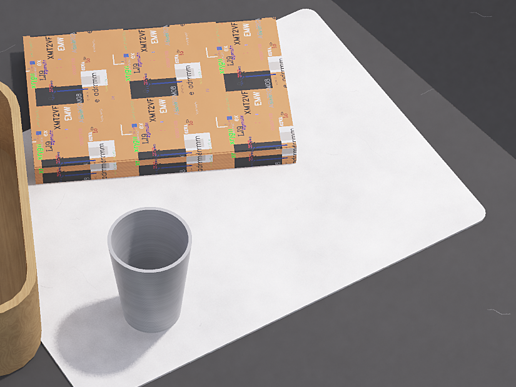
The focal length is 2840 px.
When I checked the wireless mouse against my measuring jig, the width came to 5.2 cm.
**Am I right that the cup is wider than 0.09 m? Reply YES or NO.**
NO

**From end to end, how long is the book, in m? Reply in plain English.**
Probably 0.23 m.

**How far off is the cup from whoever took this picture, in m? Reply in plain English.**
Estimated at 2.37 m.

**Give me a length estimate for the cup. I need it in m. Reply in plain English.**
around 0.11 m

